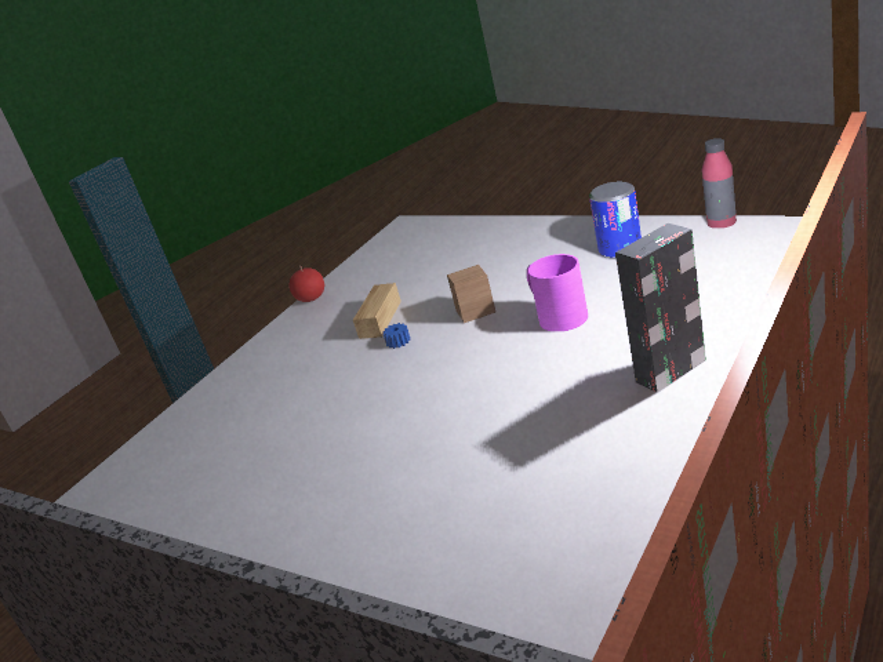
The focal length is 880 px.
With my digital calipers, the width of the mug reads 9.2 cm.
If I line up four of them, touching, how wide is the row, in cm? 36.8 cm
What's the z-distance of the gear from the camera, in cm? Roughly 181 cm
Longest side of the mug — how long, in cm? Roughly 15.4 cm
